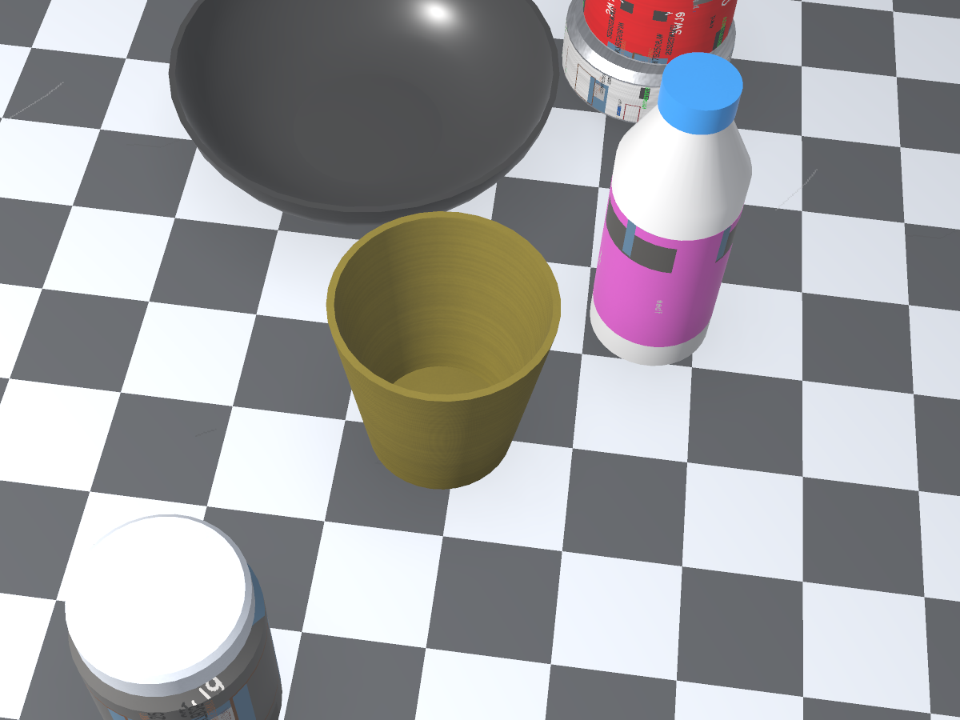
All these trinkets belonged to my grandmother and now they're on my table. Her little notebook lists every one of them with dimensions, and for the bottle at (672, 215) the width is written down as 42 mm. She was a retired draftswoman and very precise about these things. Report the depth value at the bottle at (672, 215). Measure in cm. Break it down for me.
Physical span: about 4.2 cm (given)
Opposite edges: (609, 190), (736, 226)
Span in the image = sqrt((736 - 609)^2 + (226 - 190)^2) = 132 px
Focal length: about 1450 px
Distance = focal length * physical span / span in the image = 1450 * 4.2 / 132 = 46.1 cm
